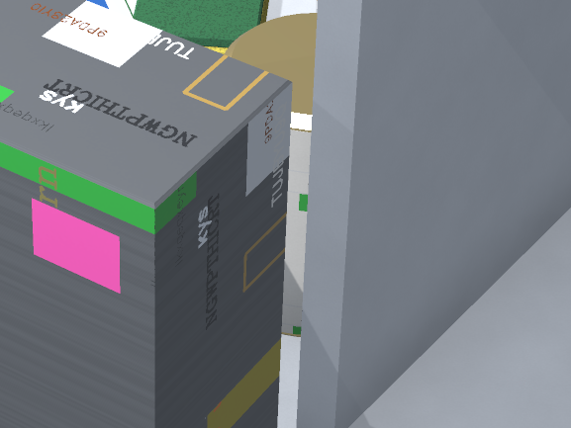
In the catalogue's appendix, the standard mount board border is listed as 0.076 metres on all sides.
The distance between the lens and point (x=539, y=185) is 0.949 metres.
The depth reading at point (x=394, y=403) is 0.895 metres.
